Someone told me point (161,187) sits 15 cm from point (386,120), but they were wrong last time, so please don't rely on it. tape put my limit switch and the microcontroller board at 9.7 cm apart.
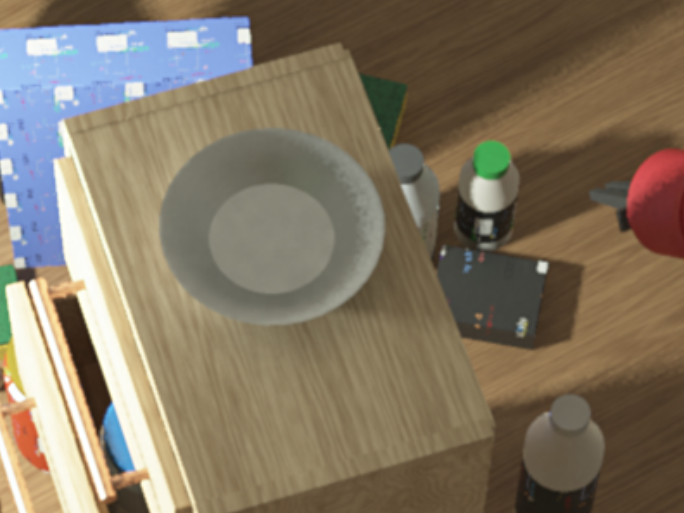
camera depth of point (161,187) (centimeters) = 214
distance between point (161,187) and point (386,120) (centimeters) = 72
